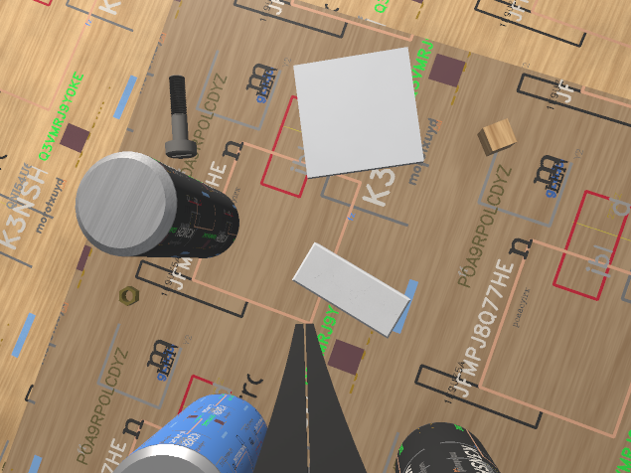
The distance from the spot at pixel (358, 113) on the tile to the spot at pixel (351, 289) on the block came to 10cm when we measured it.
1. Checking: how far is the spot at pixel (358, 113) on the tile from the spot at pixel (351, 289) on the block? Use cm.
10cm, going by the figure you gave.
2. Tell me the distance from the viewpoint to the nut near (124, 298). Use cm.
The camera is 29cm from the nut near (124, 298).
